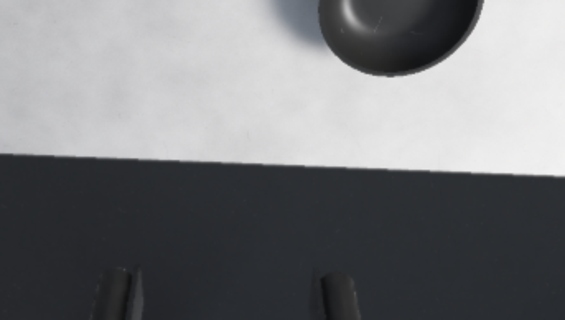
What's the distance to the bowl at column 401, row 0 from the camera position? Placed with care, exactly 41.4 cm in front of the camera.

41.4 cm.

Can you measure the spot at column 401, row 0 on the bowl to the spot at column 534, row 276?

Approx. 201.2 cm.

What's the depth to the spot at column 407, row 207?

Approx. 200.7 cm.

